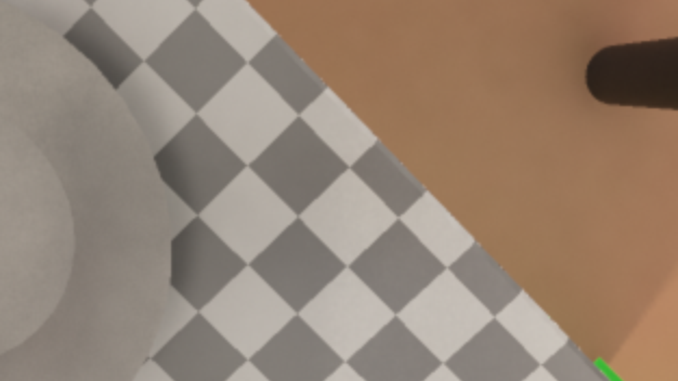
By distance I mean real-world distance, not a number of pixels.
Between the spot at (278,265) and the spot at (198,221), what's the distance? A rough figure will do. 0.03 meters
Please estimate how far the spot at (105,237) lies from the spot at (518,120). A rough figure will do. 1.02 meters
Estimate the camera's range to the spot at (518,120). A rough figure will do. 1.2 meters
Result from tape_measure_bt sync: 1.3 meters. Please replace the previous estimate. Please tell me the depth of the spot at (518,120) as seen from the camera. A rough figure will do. 1.3 meters
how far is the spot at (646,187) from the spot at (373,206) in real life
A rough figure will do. 1.15 meters
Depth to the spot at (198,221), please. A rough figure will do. 0.28 meters
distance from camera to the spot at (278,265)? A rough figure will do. 0.29 meters
